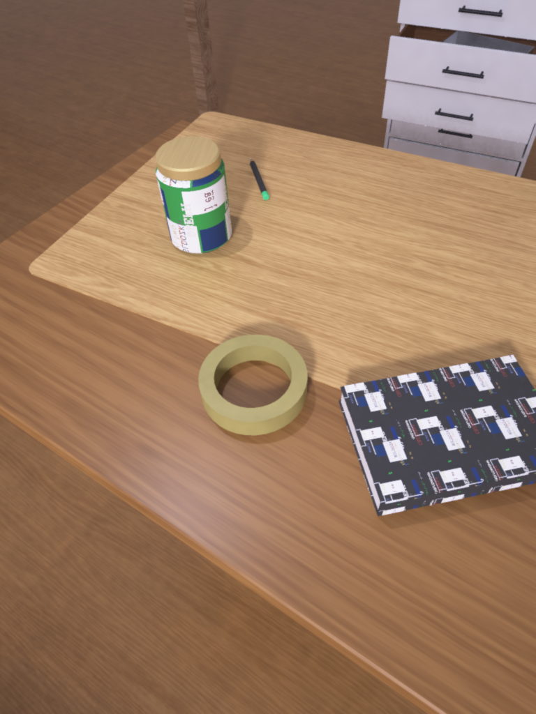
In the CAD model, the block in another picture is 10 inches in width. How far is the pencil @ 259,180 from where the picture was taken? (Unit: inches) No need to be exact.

About 30 inches.

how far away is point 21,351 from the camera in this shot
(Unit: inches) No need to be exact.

About 23 inches.

